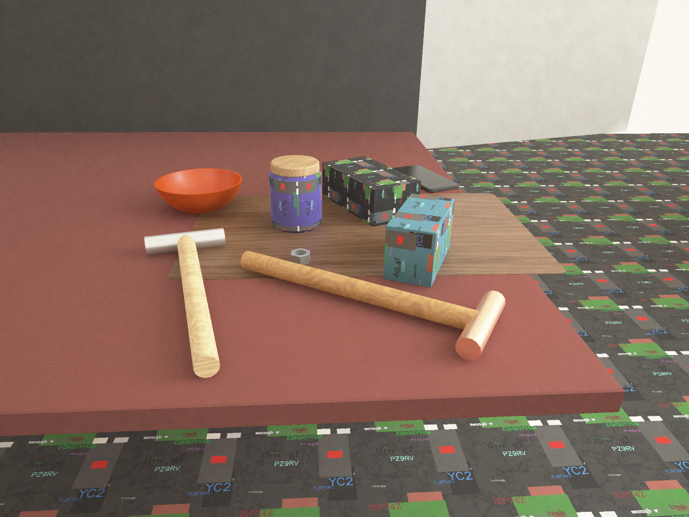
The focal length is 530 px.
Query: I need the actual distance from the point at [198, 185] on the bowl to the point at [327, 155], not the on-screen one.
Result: That's roughly 0.378 meters.
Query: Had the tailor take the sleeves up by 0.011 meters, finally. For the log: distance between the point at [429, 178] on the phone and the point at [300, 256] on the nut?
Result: It comes to 0.444 meters.
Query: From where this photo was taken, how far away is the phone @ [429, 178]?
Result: Looks like 1.067 meters.
